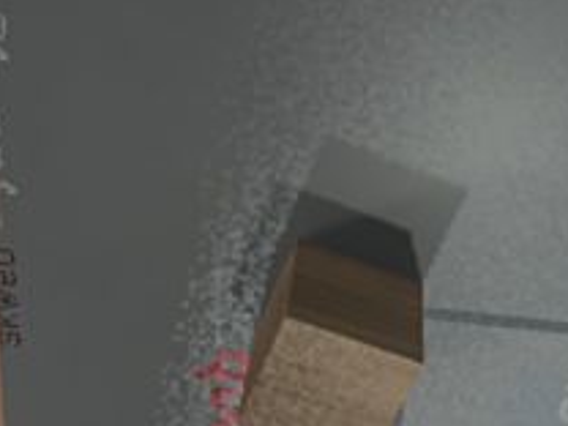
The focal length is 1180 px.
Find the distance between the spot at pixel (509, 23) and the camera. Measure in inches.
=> 9
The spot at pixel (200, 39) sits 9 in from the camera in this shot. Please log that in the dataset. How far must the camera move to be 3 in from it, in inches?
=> 6
